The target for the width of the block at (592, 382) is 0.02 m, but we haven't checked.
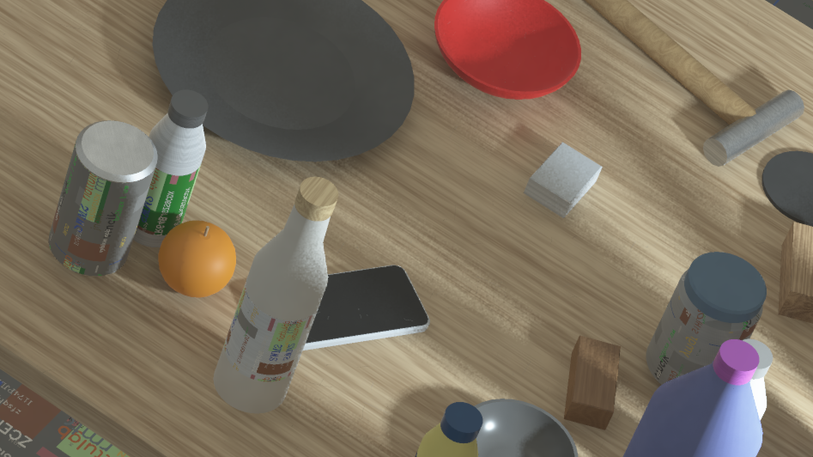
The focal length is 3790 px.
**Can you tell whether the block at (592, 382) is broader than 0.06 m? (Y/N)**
N

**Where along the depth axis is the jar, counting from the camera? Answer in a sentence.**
The distance from the camera to the jar is 3.06 m.

